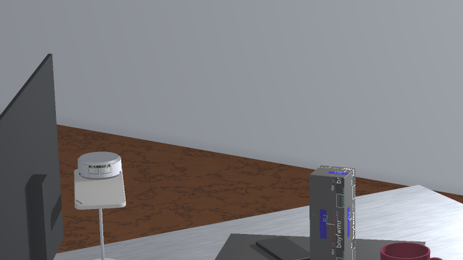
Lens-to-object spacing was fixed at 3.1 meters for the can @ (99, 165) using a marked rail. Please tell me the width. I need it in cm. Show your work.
Distance ≈ 310.0 cm (from the question)
Edge pixels: (77, 167), (120, 164)
Apparent size = √((120 − 77)² + (167 − 164)²) = 43 px
Focal length ≈ 1590 px
Real size = distance × apparent size / focal length = 310.0 × 43 / 1590 = 8.4 cm
